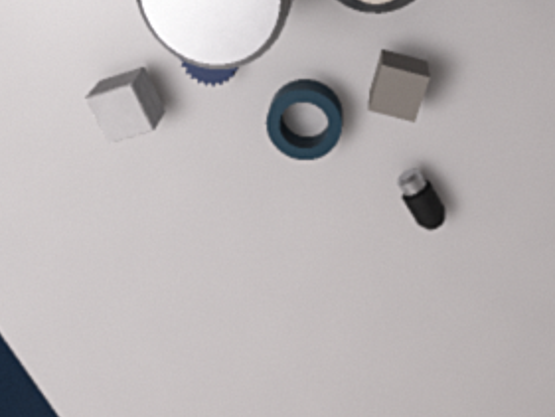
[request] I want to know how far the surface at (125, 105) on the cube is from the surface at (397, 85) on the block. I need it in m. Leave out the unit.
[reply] 0.169
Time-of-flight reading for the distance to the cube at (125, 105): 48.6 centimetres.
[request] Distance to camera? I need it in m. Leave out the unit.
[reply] 0.486
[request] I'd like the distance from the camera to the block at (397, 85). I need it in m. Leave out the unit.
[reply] 0.461
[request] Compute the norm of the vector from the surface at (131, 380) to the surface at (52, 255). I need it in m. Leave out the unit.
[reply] 0.132
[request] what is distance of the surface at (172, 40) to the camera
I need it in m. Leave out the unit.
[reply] 0.38
